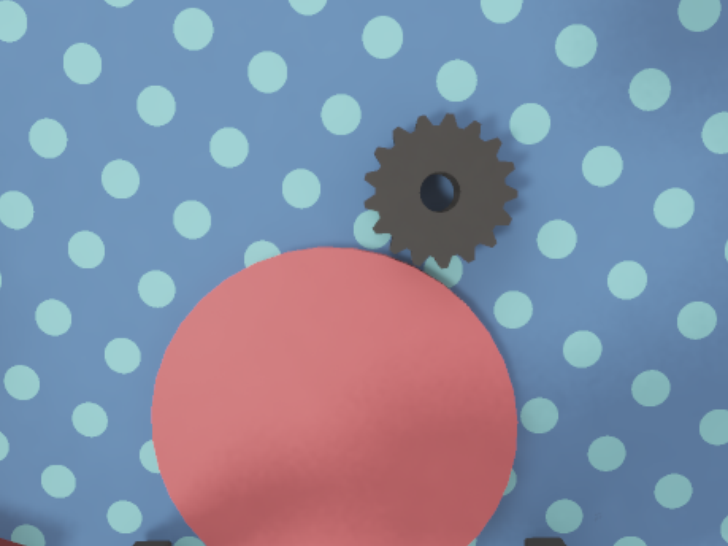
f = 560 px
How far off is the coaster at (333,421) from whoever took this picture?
13.8 cm

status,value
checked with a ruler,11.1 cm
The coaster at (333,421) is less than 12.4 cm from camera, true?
yep

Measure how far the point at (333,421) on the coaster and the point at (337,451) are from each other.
0.6 cm

